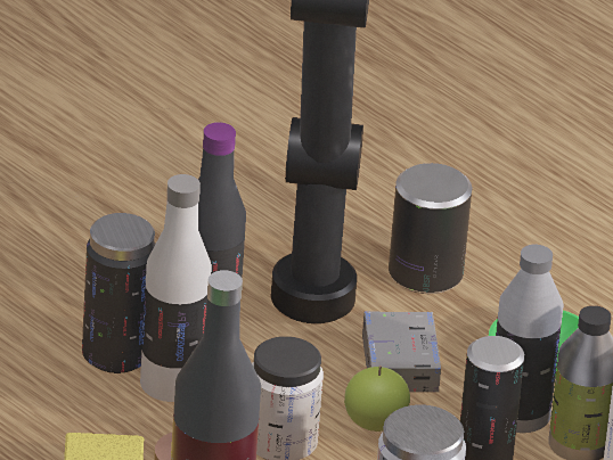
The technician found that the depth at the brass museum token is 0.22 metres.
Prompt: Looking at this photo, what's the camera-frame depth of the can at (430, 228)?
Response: 4.94 metres.

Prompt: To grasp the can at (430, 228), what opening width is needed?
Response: 0.07 metres.

